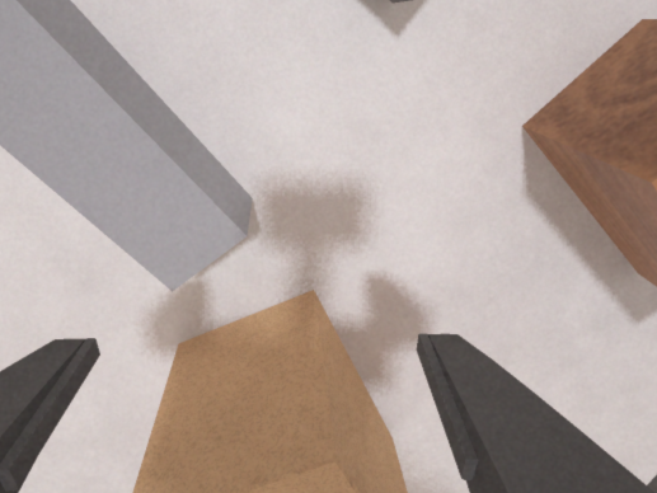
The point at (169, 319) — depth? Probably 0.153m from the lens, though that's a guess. roughly 0.199m
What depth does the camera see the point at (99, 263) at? roughly 0.18m
